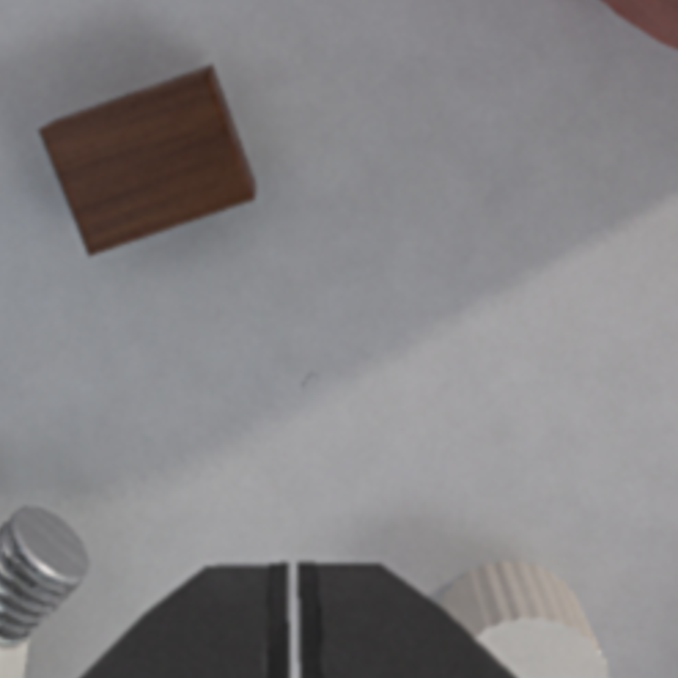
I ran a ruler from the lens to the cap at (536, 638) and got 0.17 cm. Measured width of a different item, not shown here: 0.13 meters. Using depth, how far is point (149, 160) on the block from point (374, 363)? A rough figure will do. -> 0.05 meters
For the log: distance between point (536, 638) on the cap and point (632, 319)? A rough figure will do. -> 0.05 meters
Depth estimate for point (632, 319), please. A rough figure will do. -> 0.17 meters
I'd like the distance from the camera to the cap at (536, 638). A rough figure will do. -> It looks closer to 0.17 meters, so I'd double-check that 0.17 cm.
